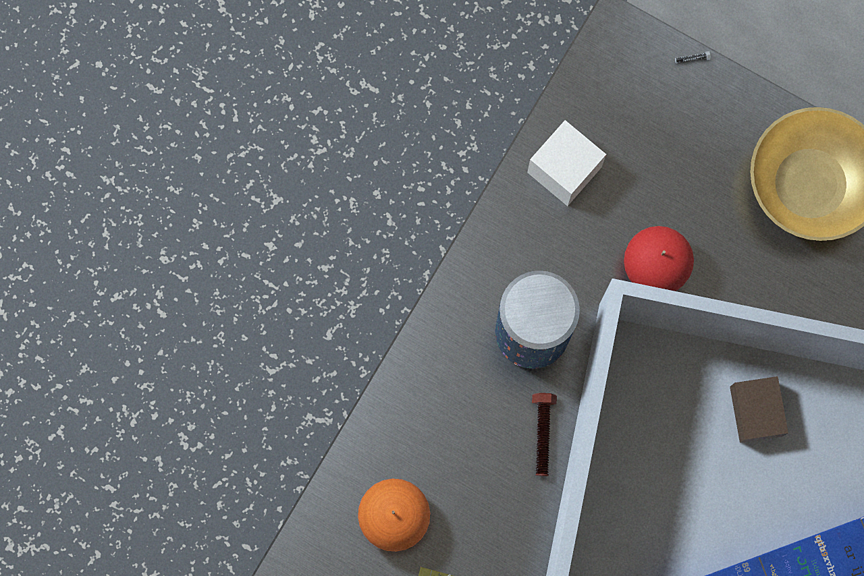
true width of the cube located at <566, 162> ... 0.05 m
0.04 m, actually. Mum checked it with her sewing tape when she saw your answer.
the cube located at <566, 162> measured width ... 0.04 m
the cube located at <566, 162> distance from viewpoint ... 1.29 m
